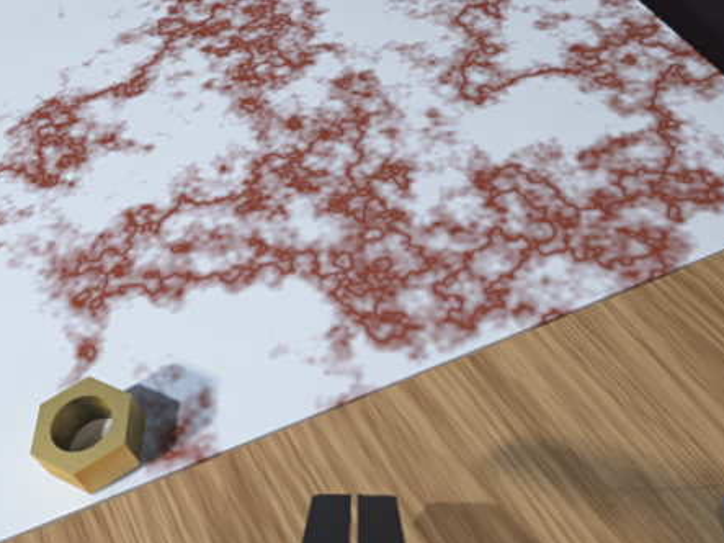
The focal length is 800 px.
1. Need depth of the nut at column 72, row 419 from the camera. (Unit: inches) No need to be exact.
7
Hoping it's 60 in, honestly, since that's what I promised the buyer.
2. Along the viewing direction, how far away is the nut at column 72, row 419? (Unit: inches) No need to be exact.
7
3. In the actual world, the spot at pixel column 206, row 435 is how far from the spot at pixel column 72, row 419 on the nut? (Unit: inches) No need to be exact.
1
